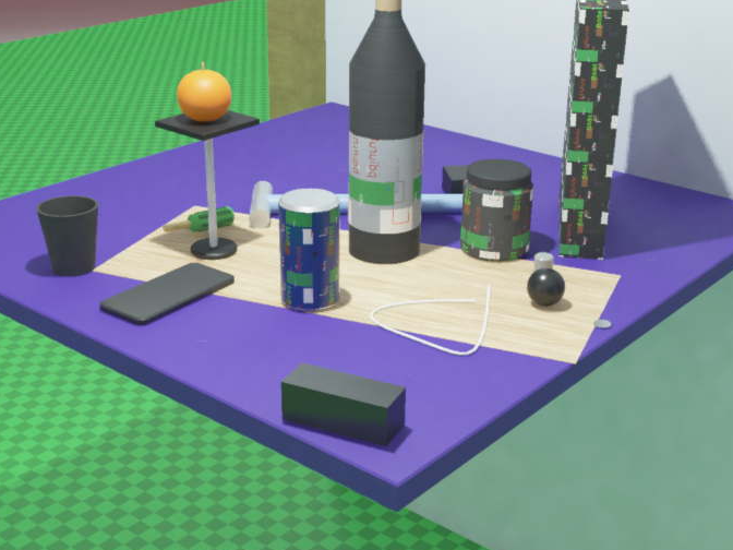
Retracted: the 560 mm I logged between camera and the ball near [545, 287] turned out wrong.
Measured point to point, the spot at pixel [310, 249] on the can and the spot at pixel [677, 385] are 781 mm apart.
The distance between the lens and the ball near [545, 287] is 1232 mm.
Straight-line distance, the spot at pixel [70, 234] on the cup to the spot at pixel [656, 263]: 694 mm.
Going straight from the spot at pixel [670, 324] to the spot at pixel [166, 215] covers 770 mm.
